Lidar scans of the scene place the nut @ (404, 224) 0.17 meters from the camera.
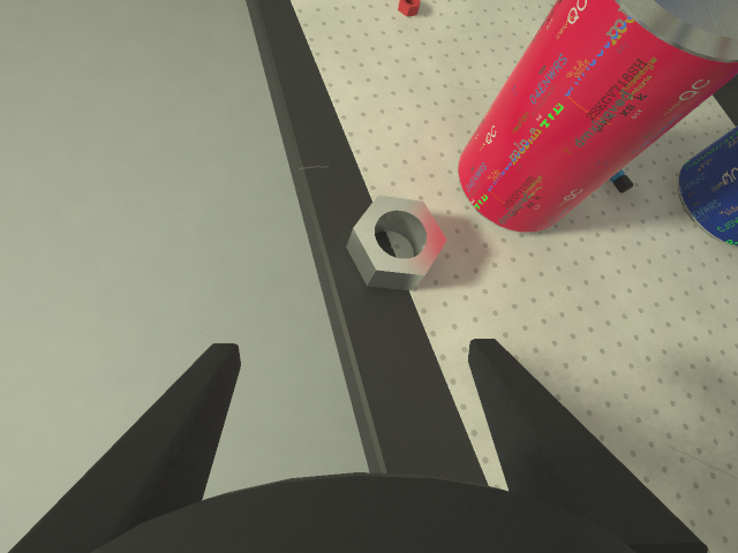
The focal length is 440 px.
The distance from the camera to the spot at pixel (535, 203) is 0.17 meters.
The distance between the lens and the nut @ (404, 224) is 0.17 meters.
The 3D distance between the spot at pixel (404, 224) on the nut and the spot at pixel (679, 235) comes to 0.14 meters.
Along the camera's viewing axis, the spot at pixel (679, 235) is 0.21 meters out.
